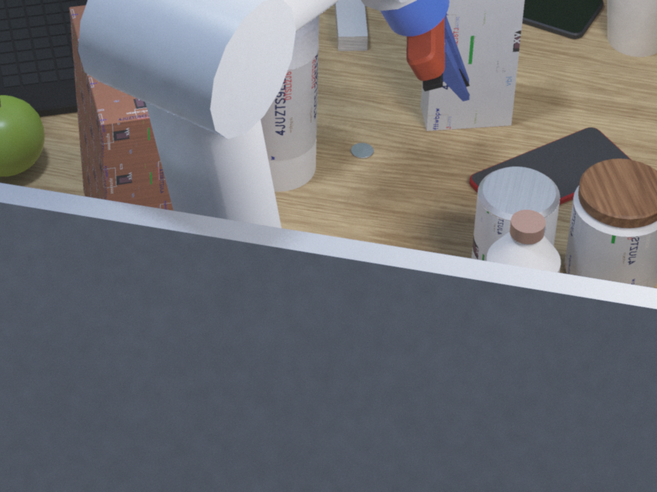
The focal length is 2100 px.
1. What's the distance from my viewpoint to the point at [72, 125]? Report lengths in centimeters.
211 cm.
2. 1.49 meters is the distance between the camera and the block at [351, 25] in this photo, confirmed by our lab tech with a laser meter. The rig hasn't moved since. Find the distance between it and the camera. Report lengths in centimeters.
149 cm.
